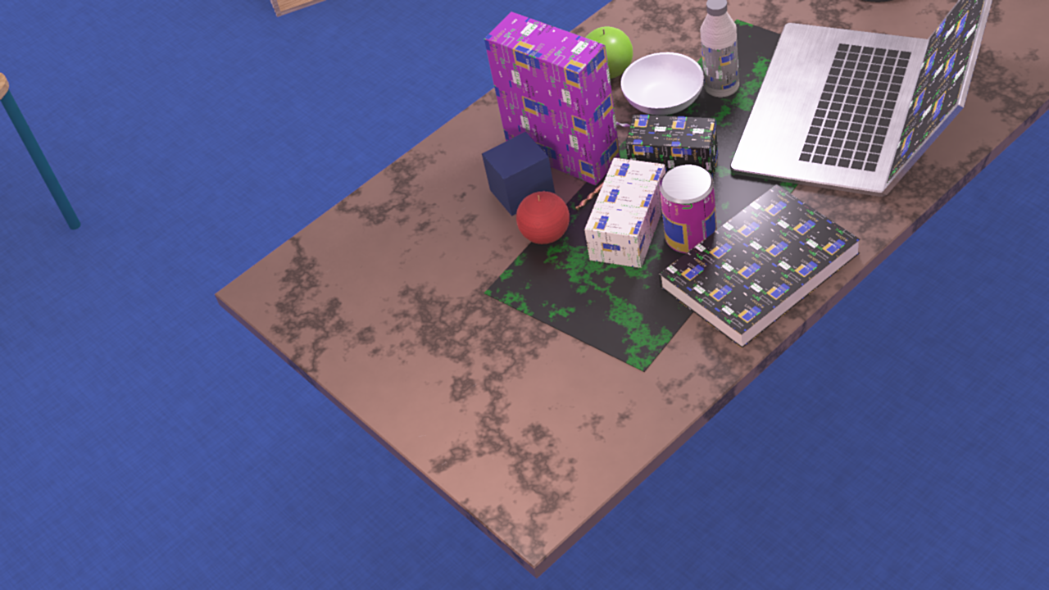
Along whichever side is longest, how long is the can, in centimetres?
Probably 12 centimetres.
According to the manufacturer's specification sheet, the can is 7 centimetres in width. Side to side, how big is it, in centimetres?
7 centimetres wide.
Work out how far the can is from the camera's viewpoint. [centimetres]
The depth is 201 centimetres.
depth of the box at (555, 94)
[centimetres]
The camera is 210 centimetres from the box at (555, 94).
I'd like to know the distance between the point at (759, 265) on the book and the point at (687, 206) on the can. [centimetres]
It comes to 12 centimetres.
